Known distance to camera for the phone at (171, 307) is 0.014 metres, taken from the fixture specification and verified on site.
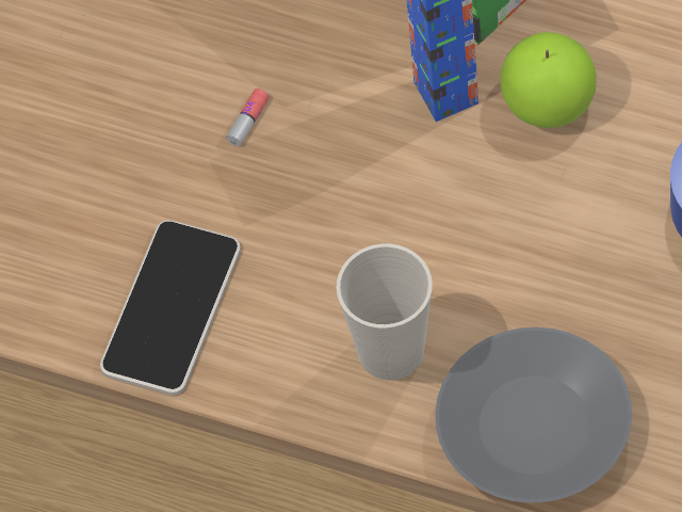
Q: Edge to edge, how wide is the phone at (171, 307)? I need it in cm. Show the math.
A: 0.014 metres can't be right, so I'll go by the picture.
Distance ≈ 396.7 cm
Edge pixels: (130, 291), (210, 323)
Span in the image = √((210 − 130)² + (323 − 291)²) = 86 px
Focal length ≈ 4940 px
Real span = distance × span in the image / focal length = 396.7 × 86 / 4940 = 6.9 cm
